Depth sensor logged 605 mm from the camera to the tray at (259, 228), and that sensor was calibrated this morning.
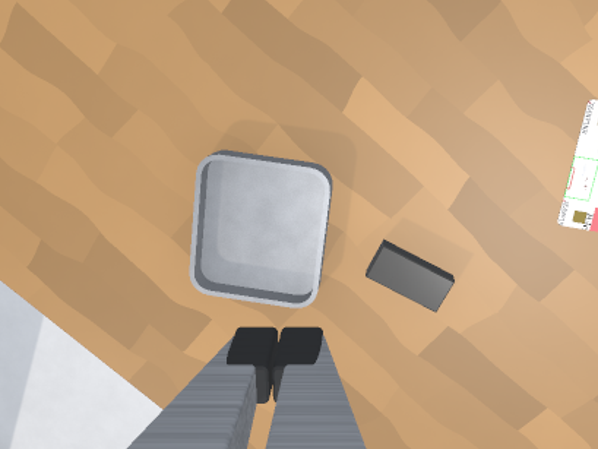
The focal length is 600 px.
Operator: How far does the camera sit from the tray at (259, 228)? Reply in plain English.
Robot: 605 mm.
